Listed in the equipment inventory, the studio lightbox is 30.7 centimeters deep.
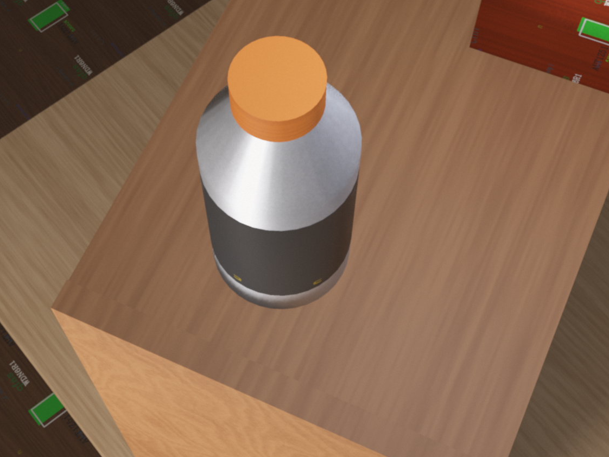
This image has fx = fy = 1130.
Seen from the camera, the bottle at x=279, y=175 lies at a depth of 35.5 centimeters.
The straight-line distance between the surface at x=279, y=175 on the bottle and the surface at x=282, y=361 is 10.5 centimeters.
